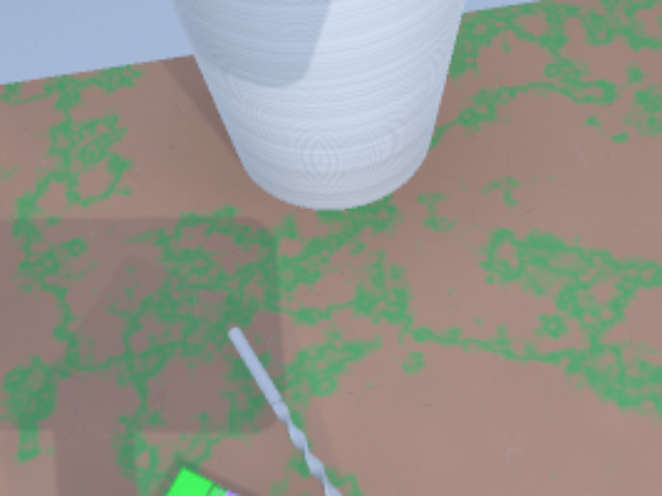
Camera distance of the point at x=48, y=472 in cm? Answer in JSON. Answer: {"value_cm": 27.8}
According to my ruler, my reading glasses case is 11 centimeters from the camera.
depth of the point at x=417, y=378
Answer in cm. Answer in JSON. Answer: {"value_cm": 28.8}
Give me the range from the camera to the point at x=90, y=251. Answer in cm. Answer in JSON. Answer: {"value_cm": 31.6}
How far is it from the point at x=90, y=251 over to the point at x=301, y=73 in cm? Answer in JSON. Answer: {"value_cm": 10}
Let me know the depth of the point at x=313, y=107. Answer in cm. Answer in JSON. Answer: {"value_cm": 26.9}
